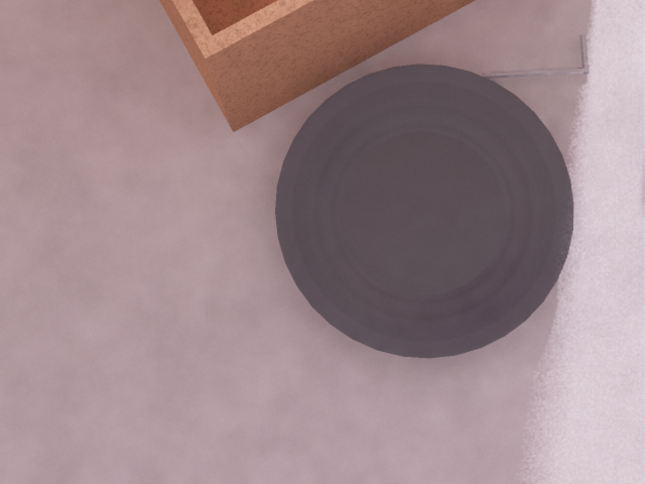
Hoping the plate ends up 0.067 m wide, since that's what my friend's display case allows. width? 0.199 m.
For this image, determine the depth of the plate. 0.801 m.
